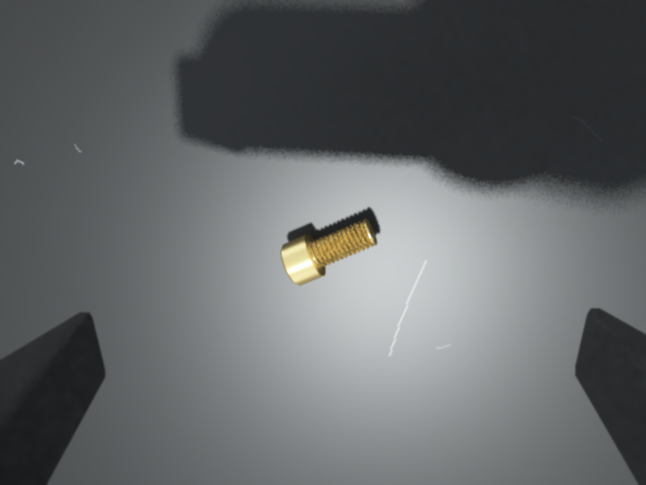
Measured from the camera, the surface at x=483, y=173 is 8 in away.
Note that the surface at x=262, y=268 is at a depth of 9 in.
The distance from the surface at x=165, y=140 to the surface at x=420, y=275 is 5 in.
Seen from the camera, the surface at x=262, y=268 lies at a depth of 9 in.
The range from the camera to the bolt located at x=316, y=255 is 8 in.
